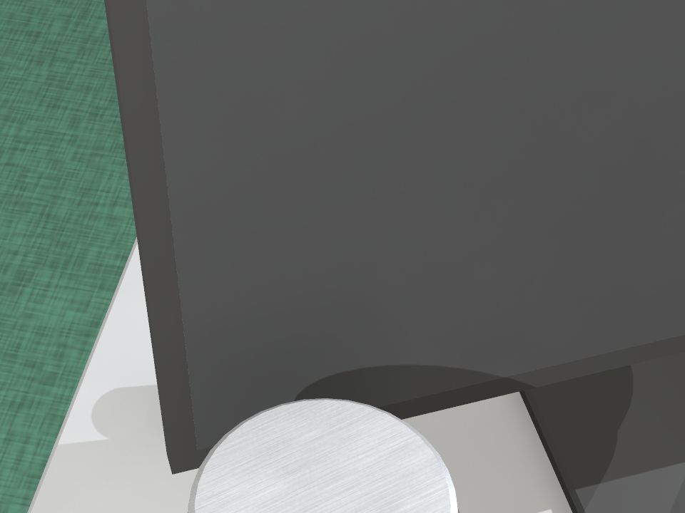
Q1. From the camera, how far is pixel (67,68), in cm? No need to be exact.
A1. About 217 cm.

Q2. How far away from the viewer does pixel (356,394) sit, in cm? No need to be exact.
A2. About 55 cm.

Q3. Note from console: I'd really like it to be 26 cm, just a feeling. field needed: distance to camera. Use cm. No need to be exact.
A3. About 55 cm.

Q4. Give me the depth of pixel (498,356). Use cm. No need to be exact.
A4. About 56 cm.

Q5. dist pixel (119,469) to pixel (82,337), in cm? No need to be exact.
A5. About 125 cm.

